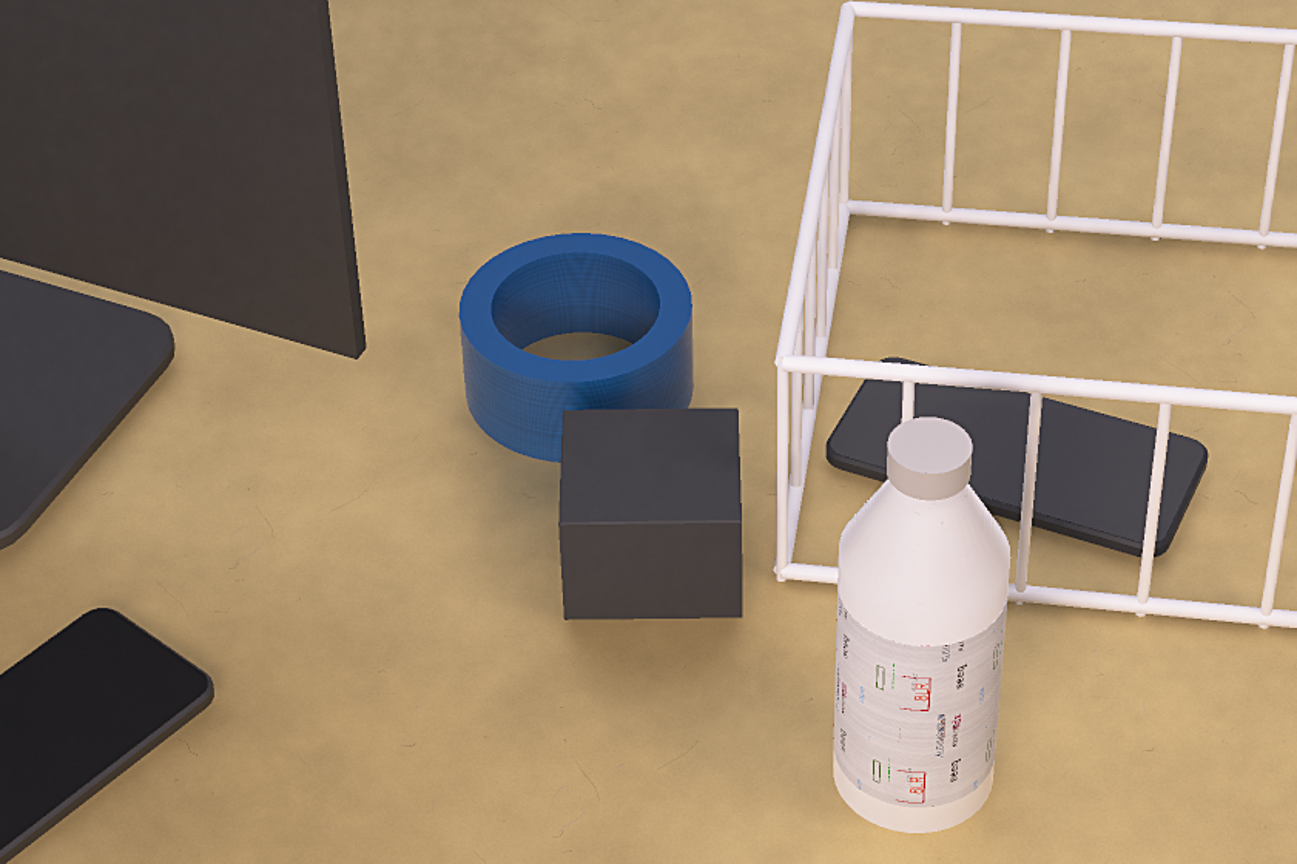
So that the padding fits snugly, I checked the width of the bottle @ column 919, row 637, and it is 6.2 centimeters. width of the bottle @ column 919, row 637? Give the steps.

True size = 6.2 cm (your figure)
Answer: 6.2 cm
